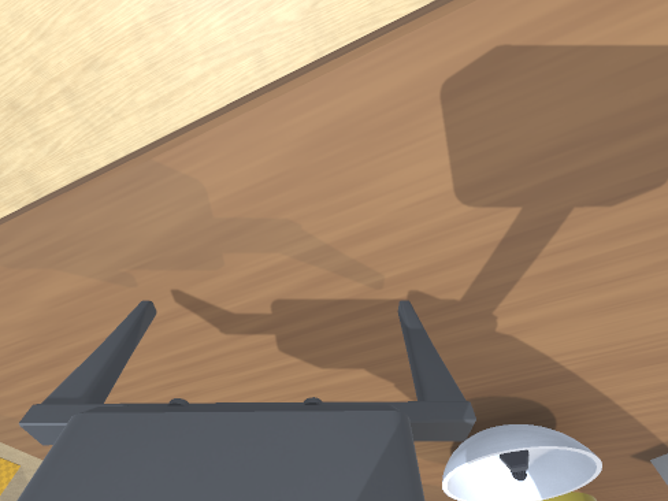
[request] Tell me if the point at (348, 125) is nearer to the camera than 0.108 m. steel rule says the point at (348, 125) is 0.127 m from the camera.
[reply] No
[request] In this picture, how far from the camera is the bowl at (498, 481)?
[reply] 0.303 m
